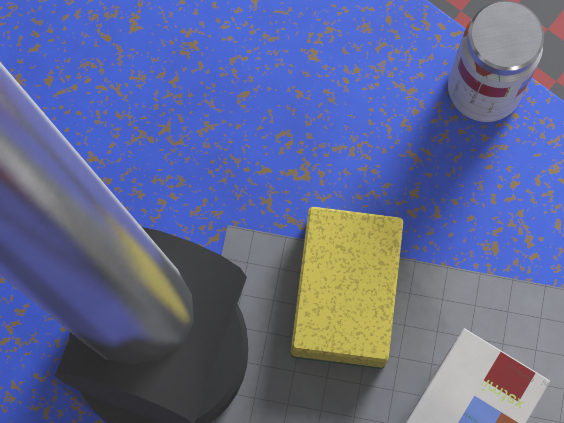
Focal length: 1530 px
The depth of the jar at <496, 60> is 44.5 in.
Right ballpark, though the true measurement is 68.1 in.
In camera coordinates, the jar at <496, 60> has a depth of 68.1 in.
